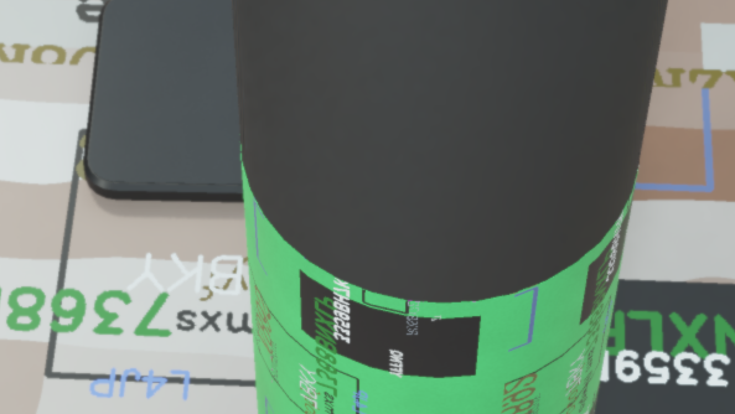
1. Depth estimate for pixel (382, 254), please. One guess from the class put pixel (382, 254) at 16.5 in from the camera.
18.4 in
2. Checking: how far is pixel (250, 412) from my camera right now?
25.2 in
